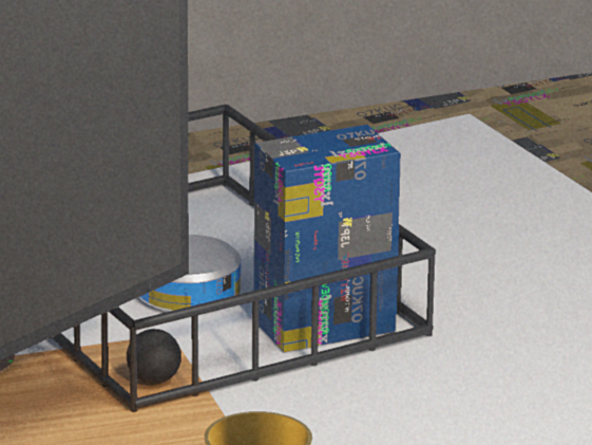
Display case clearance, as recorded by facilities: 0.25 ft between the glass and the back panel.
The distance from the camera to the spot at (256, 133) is 9.1 ft.
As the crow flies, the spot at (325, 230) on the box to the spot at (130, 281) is 0.8 ft.
